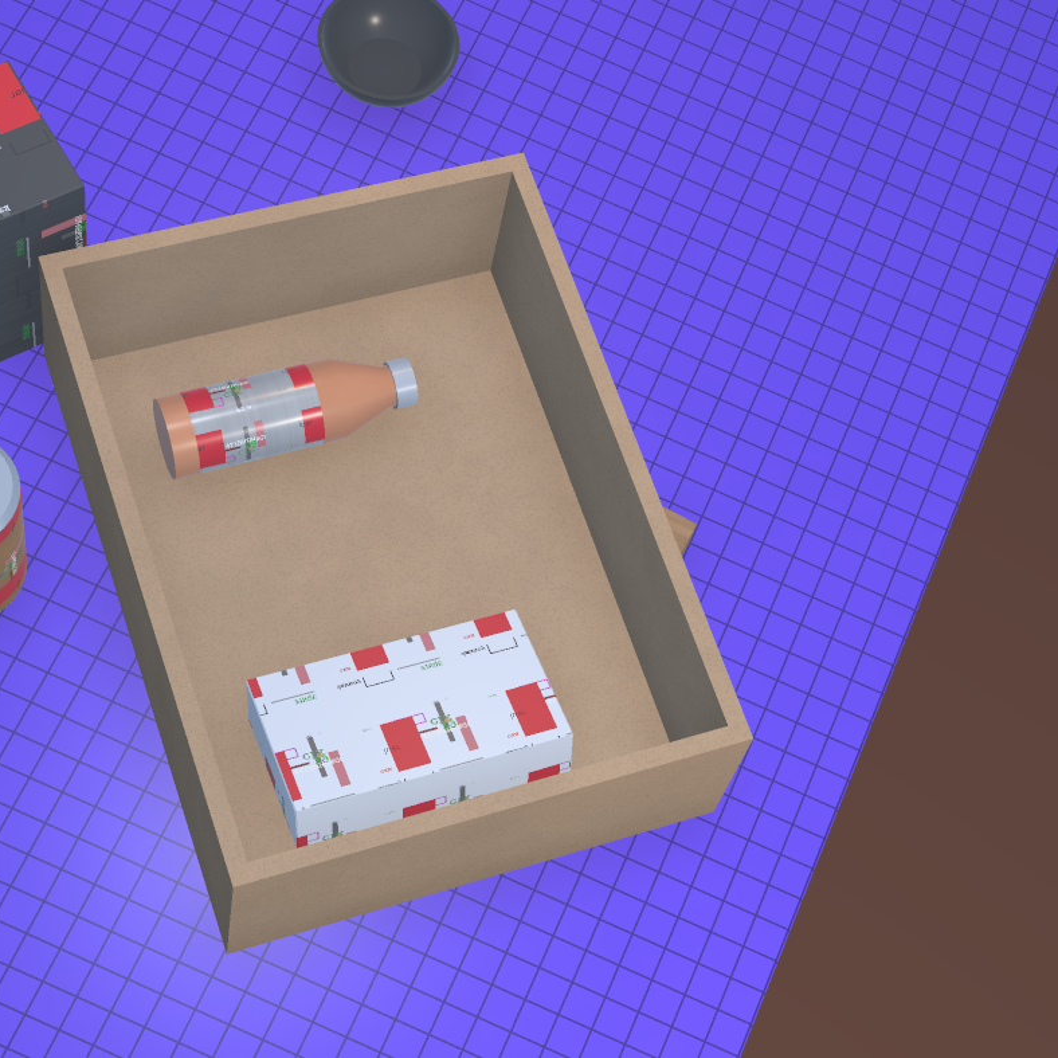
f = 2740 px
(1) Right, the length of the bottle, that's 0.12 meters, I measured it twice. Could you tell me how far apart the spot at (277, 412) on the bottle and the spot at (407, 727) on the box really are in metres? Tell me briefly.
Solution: 0.16 meters
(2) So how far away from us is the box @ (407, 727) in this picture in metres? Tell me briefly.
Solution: 1.17 meters from the camera.
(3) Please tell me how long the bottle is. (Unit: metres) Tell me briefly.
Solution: Based on your figure, 0.12 meters.
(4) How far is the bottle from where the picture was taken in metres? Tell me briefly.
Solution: Depth: 1.23 meters.
